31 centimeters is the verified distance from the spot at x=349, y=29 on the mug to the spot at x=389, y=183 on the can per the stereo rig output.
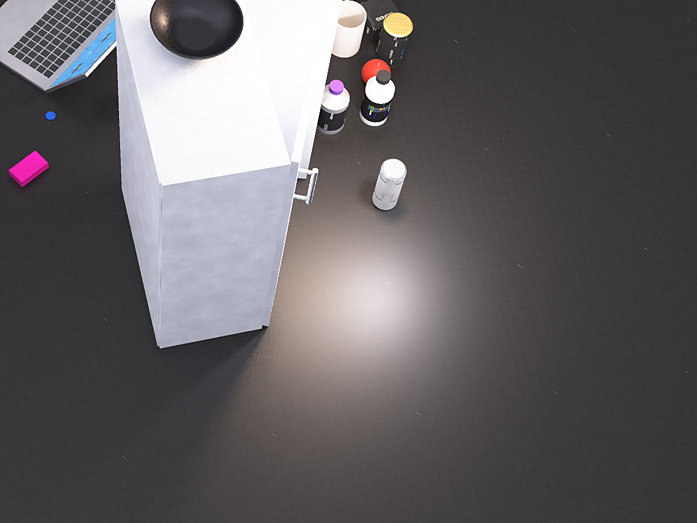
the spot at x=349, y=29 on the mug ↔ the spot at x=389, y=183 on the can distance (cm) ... 31
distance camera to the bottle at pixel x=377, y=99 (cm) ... 228
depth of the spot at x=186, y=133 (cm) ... 170
